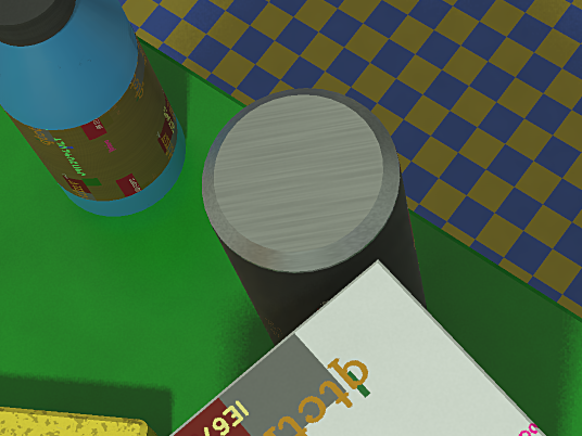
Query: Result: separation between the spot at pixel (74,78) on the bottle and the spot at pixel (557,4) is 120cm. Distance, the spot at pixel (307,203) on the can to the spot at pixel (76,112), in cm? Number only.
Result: 11.1
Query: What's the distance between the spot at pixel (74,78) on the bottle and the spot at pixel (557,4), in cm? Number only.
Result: 120
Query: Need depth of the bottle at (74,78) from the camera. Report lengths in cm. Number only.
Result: 46.2
